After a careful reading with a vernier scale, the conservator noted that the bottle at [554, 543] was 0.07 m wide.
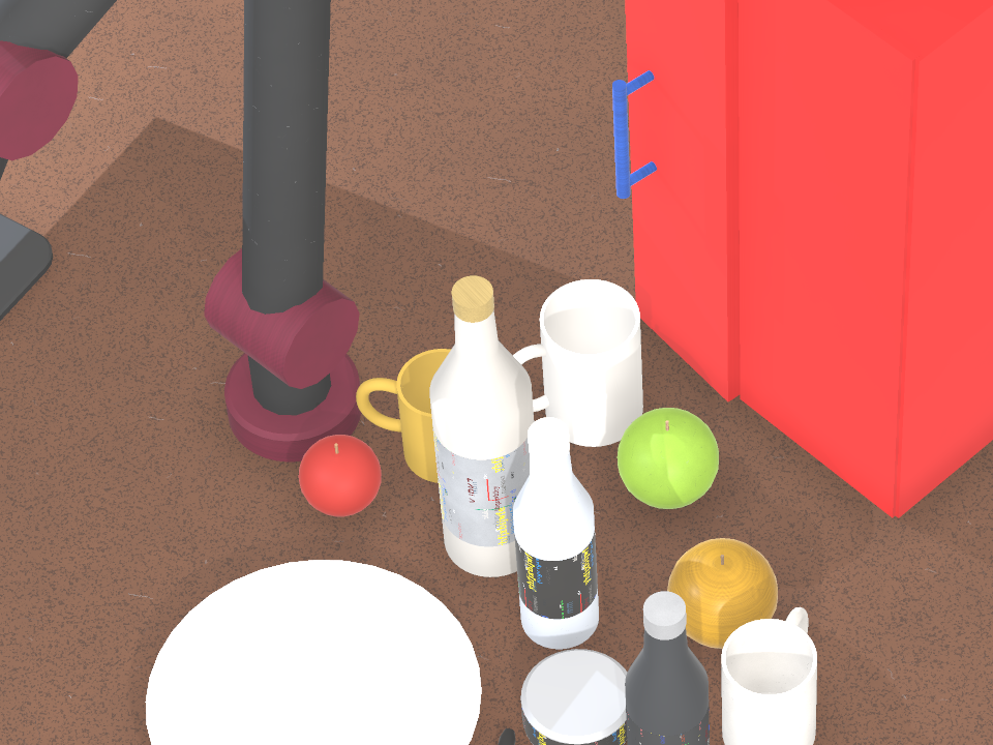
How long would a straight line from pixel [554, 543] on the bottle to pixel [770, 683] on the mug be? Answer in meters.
Approx. 0.24 m.

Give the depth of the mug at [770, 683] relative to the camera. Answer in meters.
Approx. 3.73 m.

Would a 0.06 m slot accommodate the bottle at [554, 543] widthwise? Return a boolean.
False

